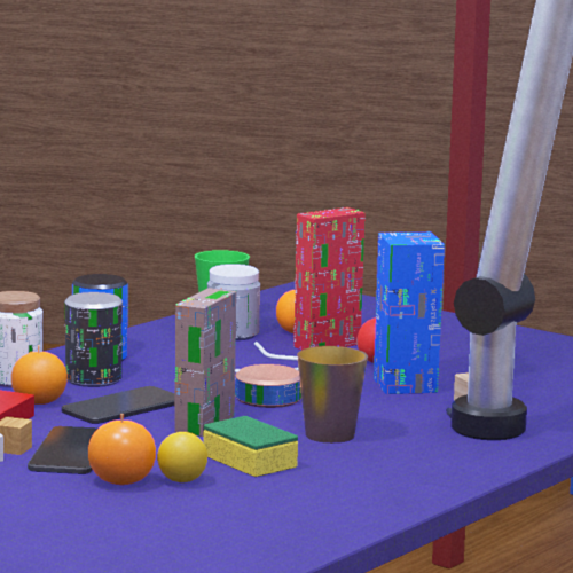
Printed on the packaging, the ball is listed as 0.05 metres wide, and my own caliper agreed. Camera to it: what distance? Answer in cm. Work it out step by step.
True span = 5.0 cm (as stated)
Endpoints: (157, 457), (206, 457)
Span in pixels = 206 - 157 = 49 px
Focal length ≈ 2130 px
Distance from the camera = focal length * true span / span in pixels = 2130 * 5.0 / 49 = 217.3 cm
